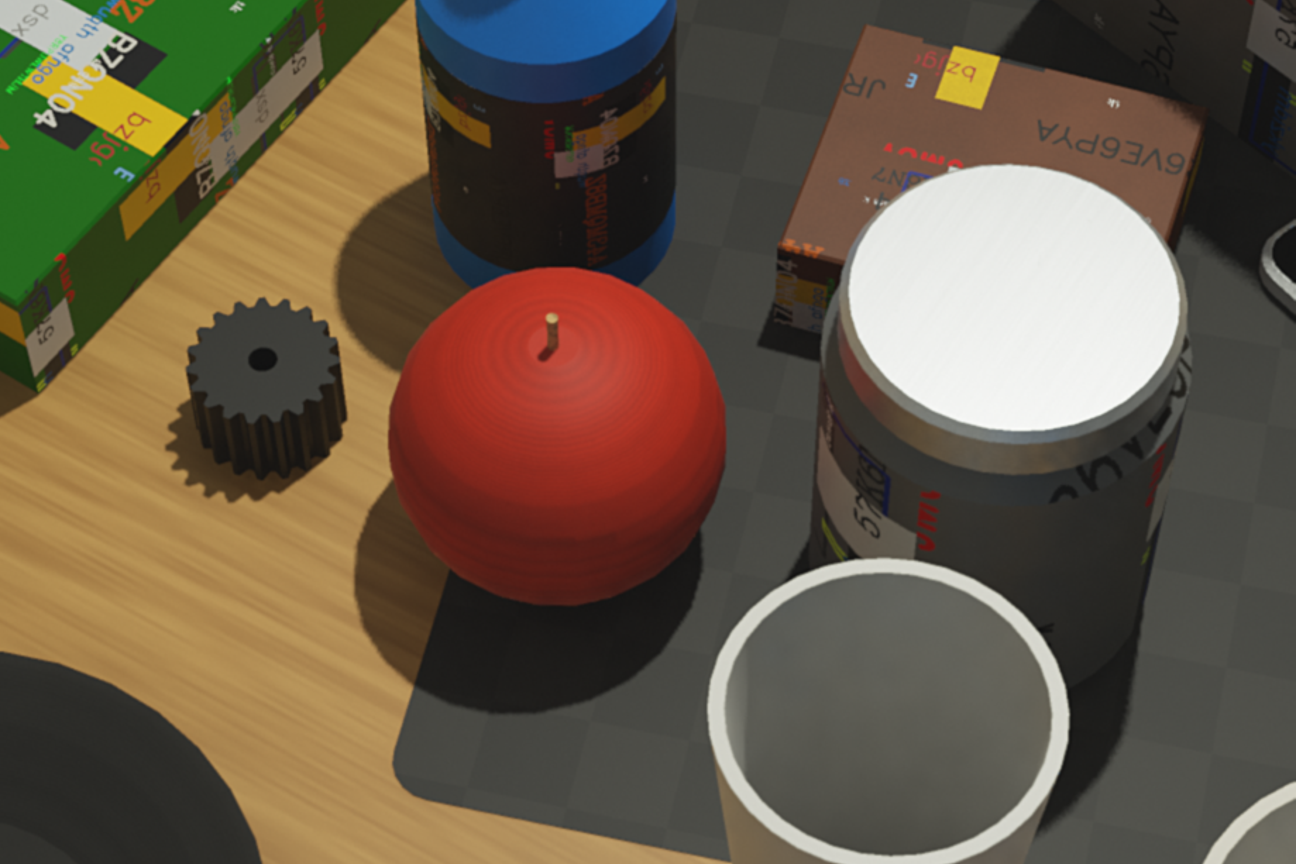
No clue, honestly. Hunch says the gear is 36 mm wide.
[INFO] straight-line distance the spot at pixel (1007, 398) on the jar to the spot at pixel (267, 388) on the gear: 190 mm
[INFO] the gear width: 35 mm
